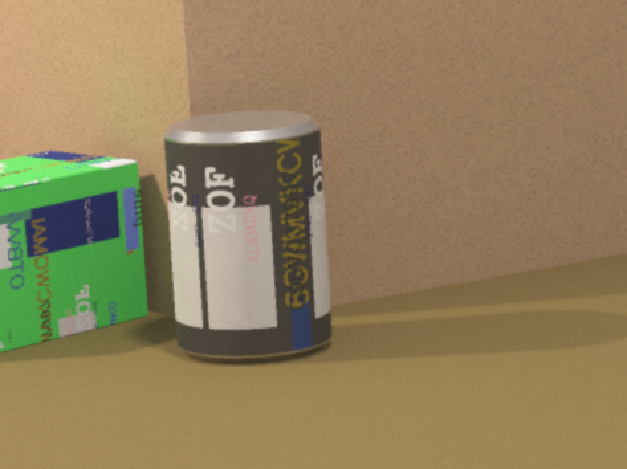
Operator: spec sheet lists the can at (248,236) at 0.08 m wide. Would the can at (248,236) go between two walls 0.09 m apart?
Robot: Yes
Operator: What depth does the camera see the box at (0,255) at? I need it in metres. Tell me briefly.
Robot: It's 1.79 m away.
